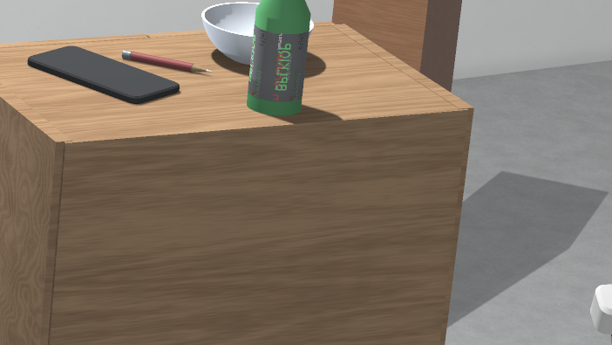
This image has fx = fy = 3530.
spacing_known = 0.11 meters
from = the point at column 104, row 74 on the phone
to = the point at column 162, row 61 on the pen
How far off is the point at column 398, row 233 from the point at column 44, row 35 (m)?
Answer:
I get 4.2 meters.
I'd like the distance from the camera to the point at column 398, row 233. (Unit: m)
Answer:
4.62 meters.
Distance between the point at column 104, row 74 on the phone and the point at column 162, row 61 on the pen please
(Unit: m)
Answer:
I'll go with the given 0.11 meters.
